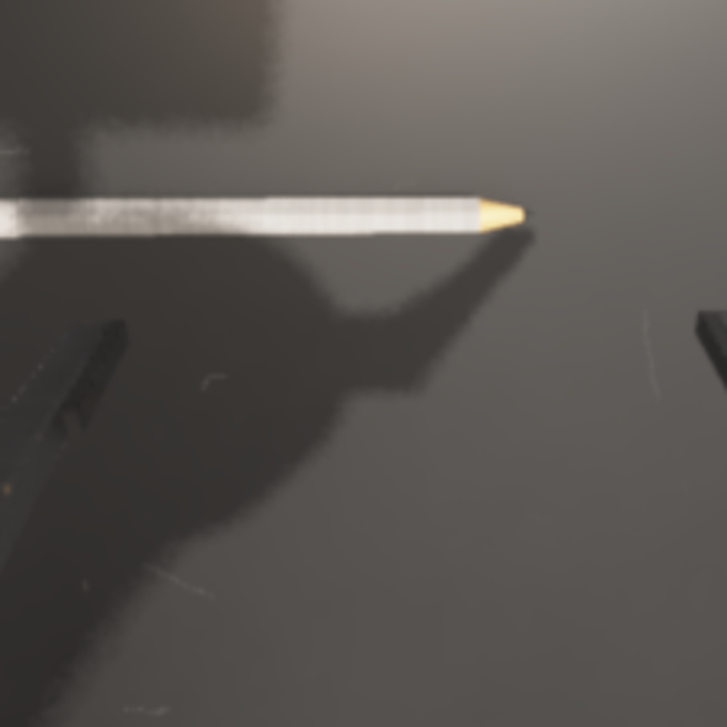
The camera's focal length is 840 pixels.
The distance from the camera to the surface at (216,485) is 25 centimetres.
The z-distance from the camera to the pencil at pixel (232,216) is 19 centimetres.
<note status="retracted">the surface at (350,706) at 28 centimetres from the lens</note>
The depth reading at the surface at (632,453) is 24 centimetres.
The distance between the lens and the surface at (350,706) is 30 centimetres.
